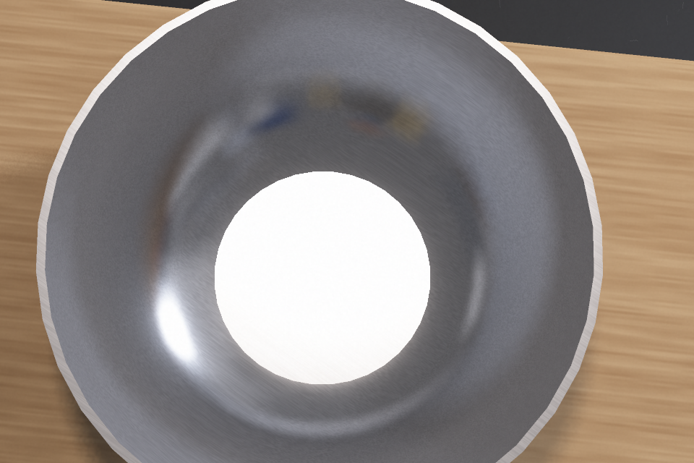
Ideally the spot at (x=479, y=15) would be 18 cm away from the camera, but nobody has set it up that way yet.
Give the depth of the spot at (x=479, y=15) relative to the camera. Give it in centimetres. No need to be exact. 156
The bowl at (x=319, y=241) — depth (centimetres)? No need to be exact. 63
